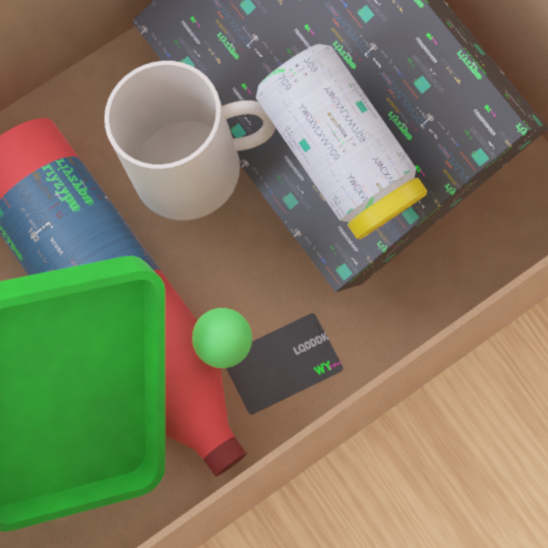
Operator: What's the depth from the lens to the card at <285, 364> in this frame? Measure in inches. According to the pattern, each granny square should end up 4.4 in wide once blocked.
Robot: 51.1 in
